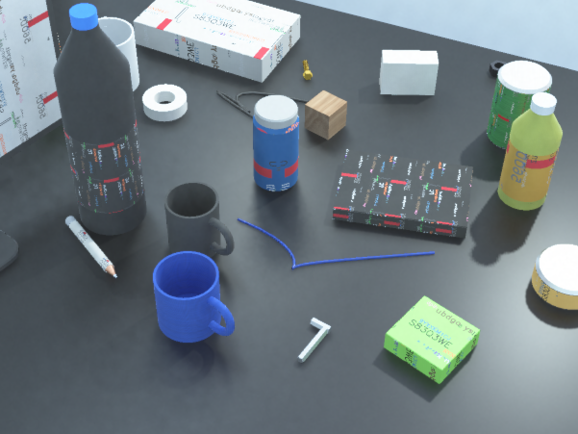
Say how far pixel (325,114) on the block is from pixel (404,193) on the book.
Approximately 17.3 cm.
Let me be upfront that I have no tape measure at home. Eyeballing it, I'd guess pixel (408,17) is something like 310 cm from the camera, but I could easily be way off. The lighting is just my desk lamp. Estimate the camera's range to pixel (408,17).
About 188.3 cm.
